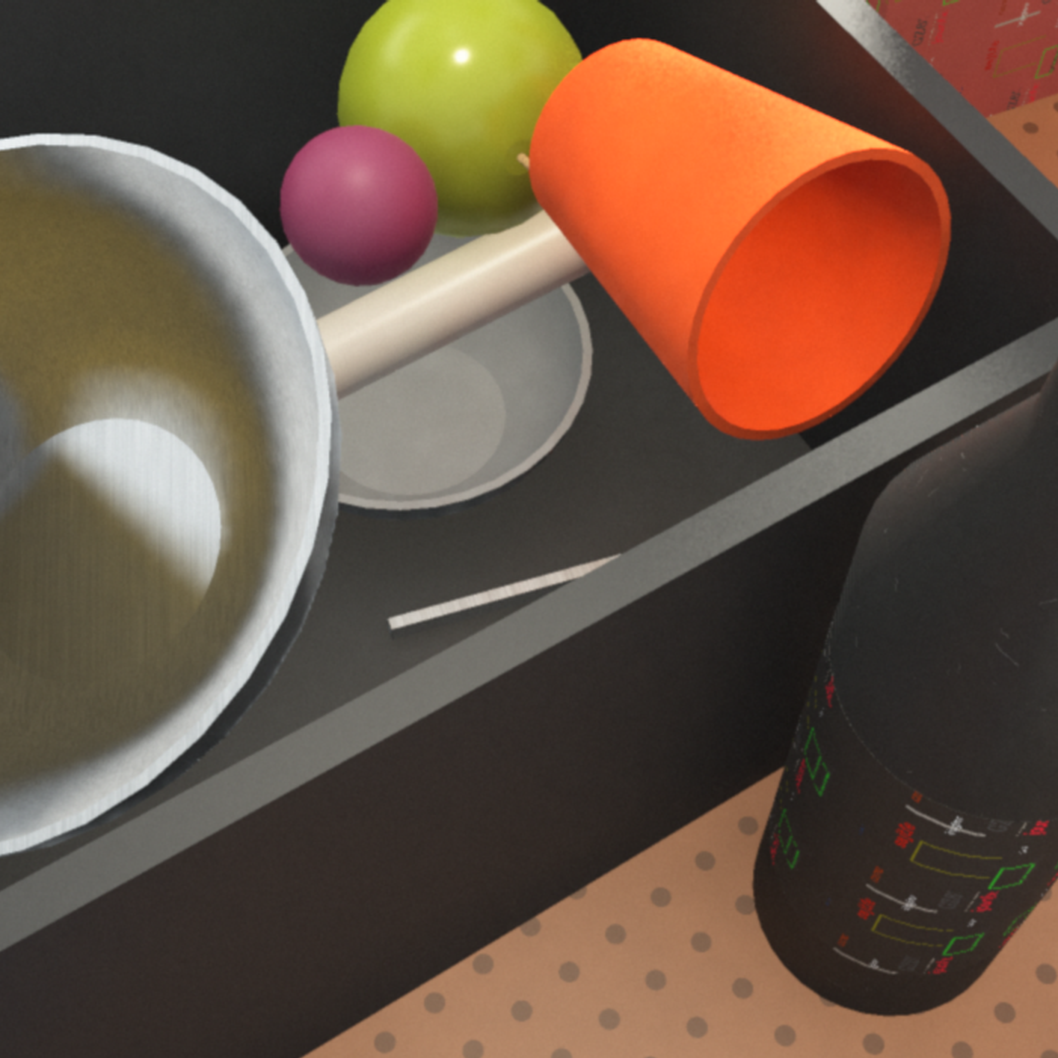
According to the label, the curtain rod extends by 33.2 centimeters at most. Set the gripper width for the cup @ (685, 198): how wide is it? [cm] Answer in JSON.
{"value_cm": 7.2}
